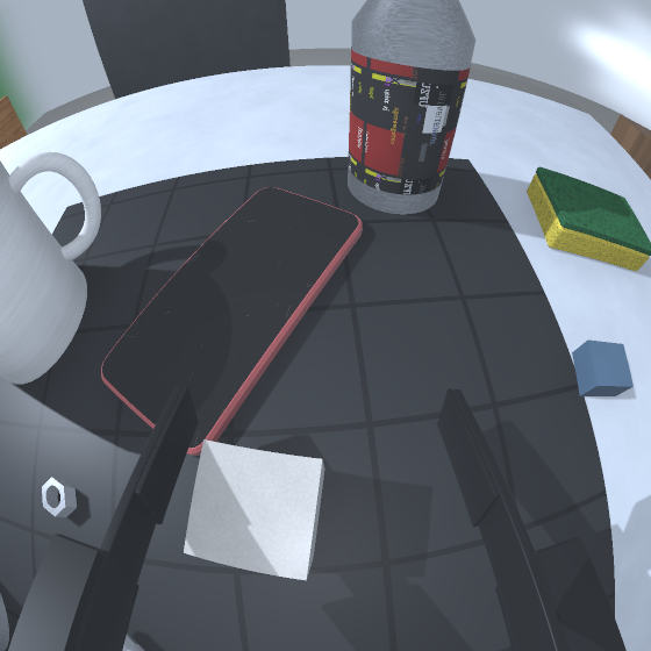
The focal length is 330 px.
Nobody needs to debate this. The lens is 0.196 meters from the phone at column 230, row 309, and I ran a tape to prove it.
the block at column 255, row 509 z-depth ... 0.109 meters.
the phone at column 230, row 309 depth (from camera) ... 0.196 meters.
